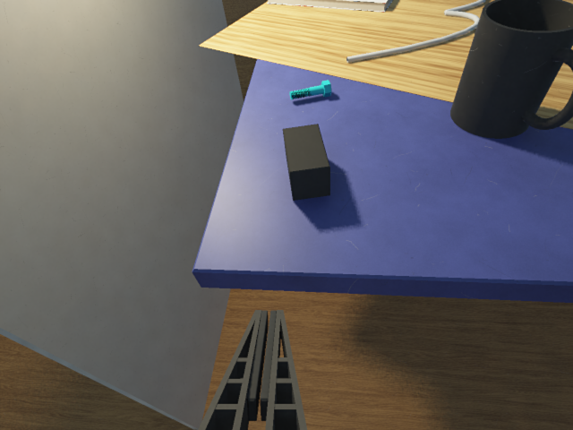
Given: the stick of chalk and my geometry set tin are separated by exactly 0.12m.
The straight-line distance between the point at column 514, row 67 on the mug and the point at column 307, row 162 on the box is 0.19m.
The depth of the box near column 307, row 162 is 0.28m.
